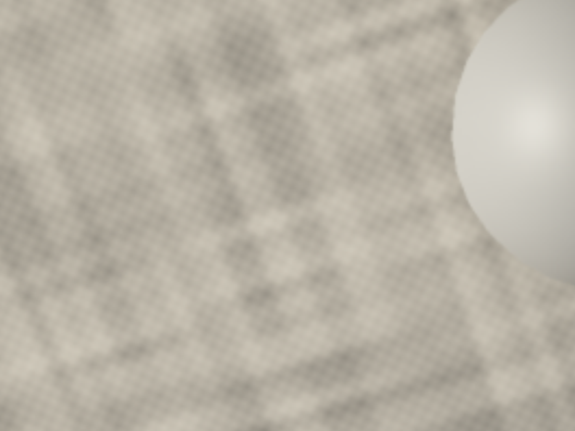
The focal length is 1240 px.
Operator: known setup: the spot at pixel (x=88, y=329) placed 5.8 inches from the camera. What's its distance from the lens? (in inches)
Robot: 5.8 inches
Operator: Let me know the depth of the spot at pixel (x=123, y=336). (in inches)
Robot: 5.8 inches
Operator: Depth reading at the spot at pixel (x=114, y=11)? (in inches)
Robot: 5.4 inches
